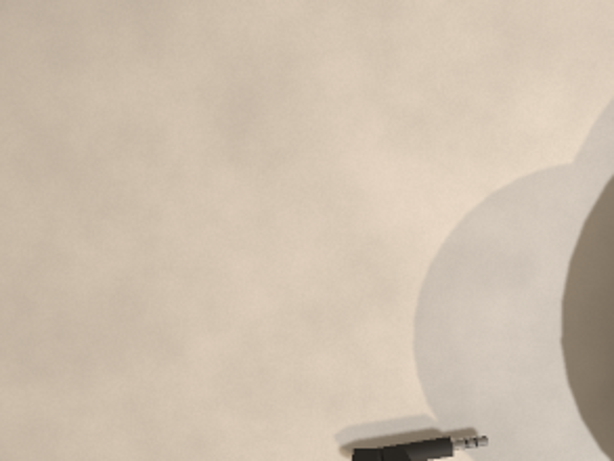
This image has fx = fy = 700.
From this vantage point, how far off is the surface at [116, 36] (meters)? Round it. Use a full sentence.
The camera sees the surface at [116, 36] at a depth of 0.24 metres.
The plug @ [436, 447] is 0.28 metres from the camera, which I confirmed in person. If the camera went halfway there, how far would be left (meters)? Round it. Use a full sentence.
It works out to 0.14 metres.
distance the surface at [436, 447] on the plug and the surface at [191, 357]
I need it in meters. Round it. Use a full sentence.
The straight-line distance between the surface at [436, 447] on the plug and the surface at [191, 357] is 0.11 metres.
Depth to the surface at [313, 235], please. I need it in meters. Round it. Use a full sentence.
The surface at [313, 235] has a depth from the camera of 0.27 metres.
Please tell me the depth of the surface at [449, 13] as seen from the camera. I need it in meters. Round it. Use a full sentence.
The camera depth at the surface at [449, 13] is 0.26 metres.
